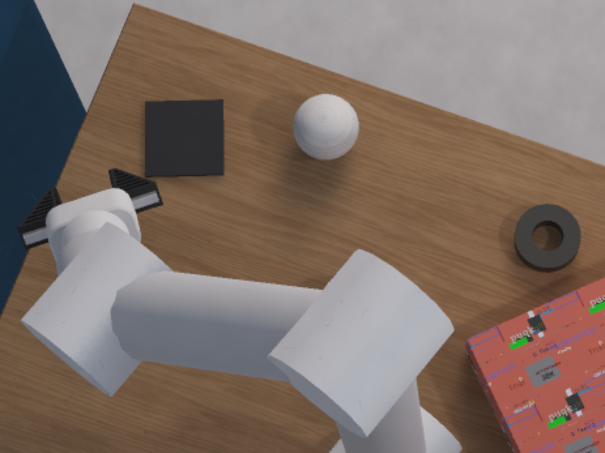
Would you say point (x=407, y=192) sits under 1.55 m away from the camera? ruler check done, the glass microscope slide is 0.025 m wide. No.
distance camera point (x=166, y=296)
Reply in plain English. Looks like 1.63 m.
